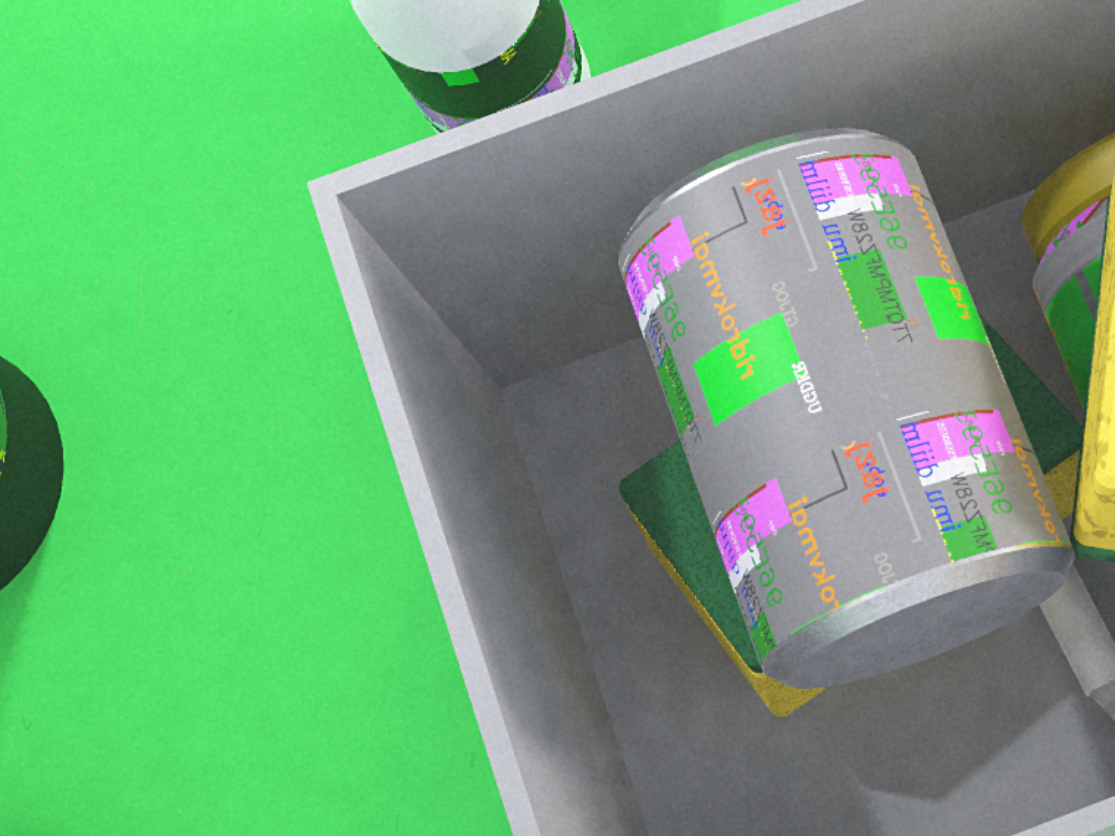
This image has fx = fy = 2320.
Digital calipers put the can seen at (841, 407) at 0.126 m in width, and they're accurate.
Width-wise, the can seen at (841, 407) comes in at 0.126 m.
